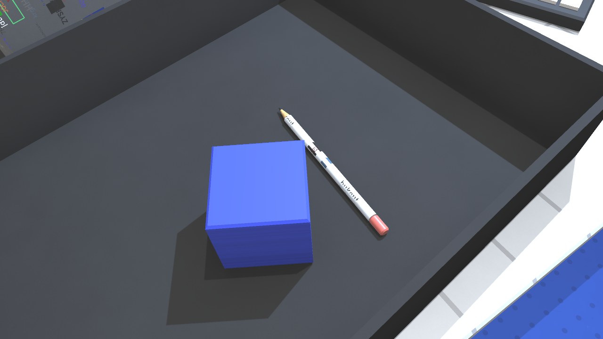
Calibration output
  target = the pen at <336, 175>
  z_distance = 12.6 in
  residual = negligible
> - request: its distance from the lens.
12.6 in
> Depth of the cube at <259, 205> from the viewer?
9.9 in
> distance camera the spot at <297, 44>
16.3 in
